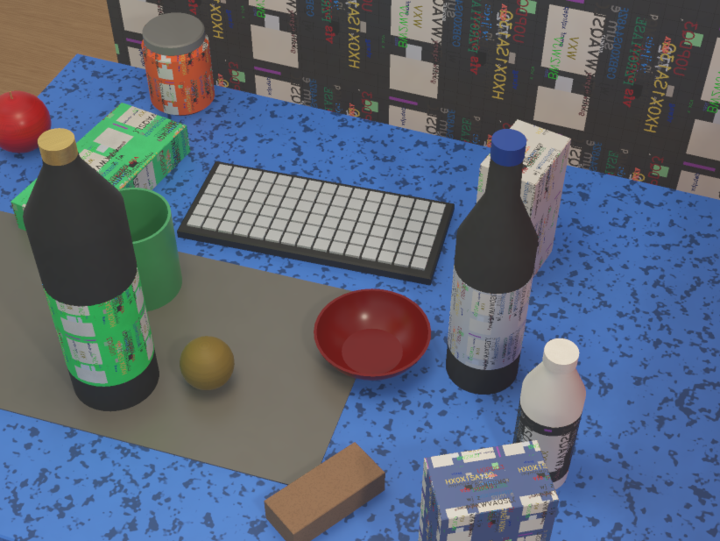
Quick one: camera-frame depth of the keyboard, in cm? 130.5
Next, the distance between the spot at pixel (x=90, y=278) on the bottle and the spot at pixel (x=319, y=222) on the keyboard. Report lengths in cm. 36.8
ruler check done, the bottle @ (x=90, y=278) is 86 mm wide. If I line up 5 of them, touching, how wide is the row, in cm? 43
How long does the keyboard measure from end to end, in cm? 30.3
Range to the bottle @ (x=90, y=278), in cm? 101.2
